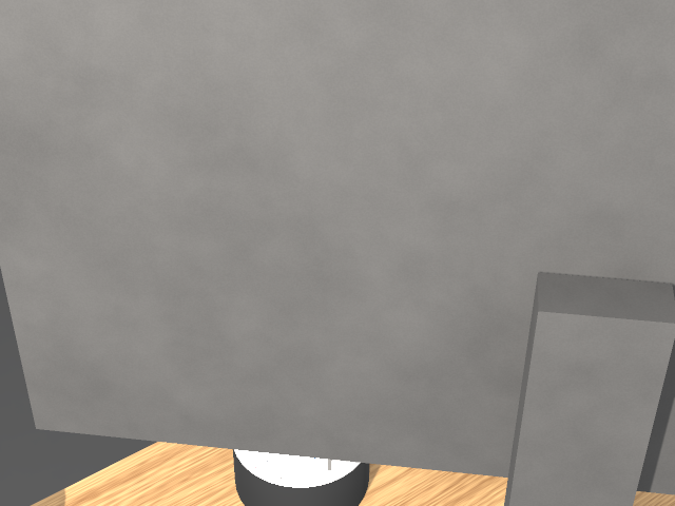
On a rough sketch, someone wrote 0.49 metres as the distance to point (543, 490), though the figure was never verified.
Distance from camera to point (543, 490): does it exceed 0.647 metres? no
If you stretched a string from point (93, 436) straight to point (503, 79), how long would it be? 1.277 metres
